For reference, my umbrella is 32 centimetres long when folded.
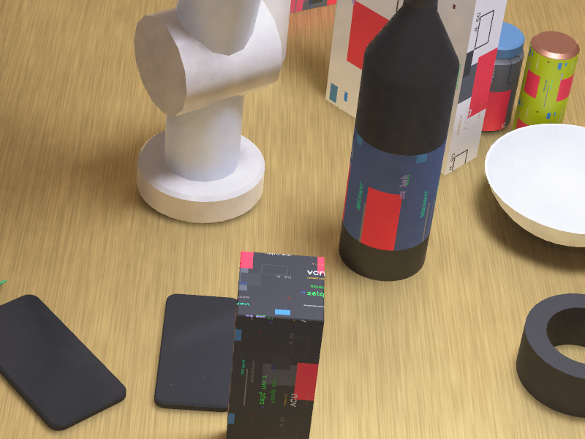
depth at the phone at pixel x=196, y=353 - 141 centimetres
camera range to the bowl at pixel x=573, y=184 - 166 centimetres
